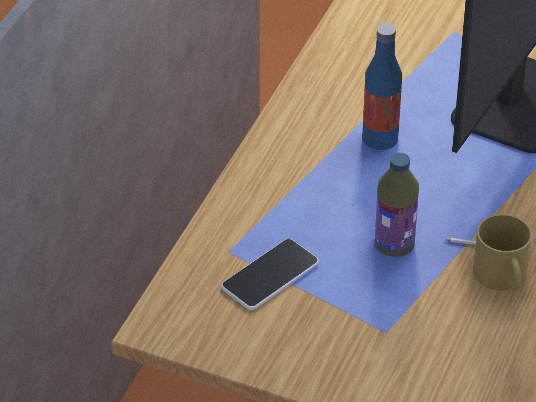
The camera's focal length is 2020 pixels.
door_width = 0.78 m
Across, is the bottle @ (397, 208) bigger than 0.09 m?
no

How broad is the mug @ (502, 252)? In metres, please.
0.08 m

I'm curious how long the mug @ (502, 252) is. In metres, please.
0.12 m

